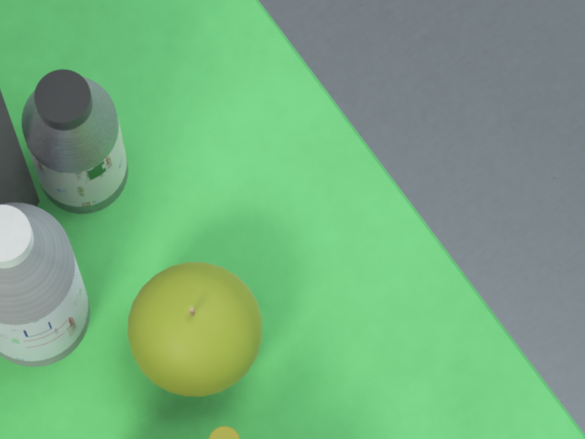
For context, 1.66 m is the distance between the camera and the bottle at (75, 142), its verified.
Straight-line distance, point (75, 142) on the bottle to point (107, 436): 0.22 m.
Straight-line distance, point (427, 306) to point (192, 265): 0.18 m.
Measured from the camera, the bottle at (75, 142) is 1.66 m away.
